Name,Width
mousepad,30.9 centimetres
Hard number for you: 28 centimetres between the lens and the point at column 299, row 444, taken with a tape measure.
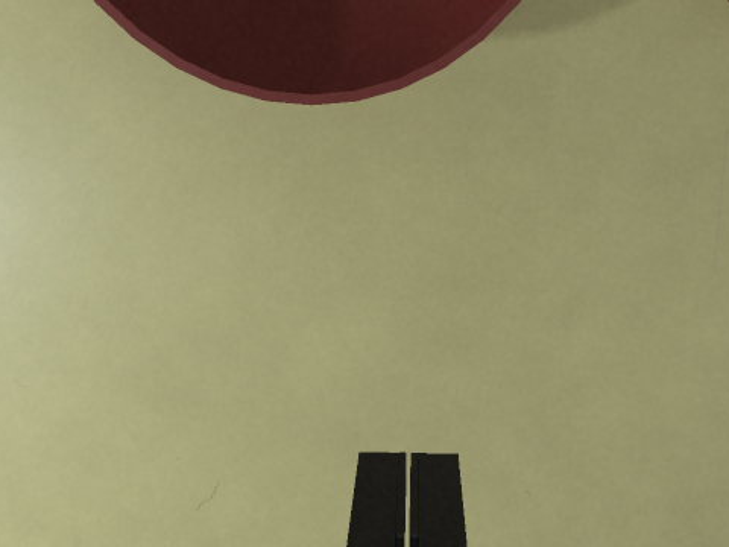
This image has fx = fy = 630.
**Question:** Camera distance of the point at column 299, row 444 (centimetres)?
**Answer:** 28 centimetres

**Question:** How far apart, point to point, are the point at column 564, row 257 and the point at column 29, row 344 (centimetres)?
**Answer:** 22.2 centimetres

